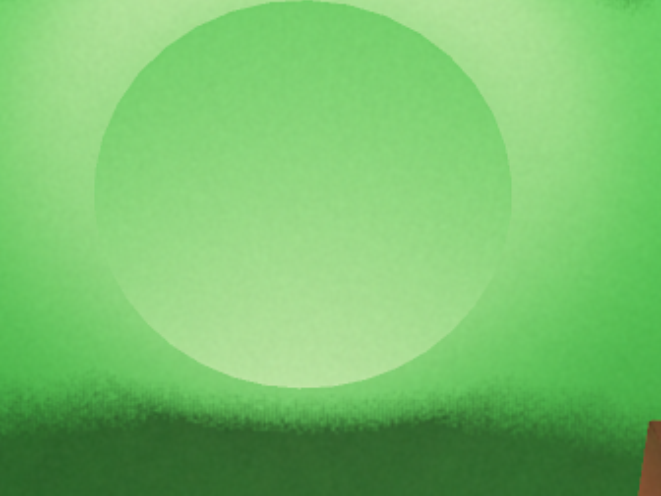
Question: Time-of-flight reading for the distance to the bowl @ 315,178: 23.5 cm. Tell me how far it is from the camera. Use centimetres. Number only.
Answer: 23.5

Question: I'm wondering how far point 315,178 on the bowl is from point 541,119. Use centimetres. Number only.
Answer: 5.4

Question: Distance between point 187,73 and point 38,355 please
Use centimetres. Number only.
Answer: 7.9

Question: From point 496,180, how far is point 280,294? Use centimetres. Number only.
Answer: 6

